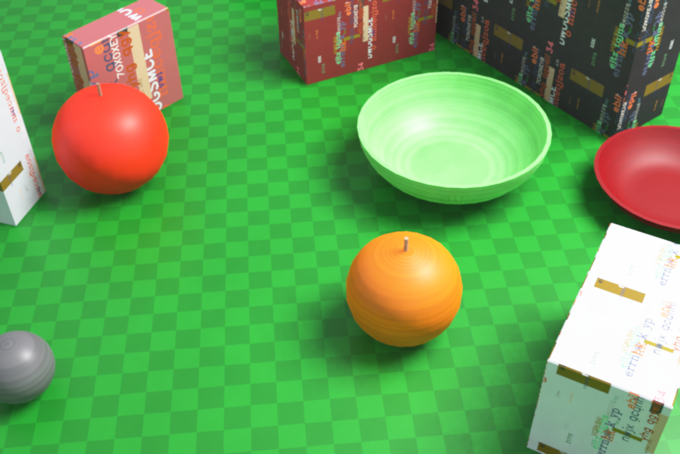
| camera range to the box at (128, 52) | 68 cm. |
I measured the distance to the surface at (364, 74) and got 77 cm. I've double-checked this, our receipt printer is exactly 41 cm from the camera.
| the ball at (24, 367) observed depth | 49 cm. |
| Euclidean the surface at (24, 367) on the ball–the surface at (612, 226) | 35 cm. |
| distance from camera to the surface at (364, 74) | 77 cm. |
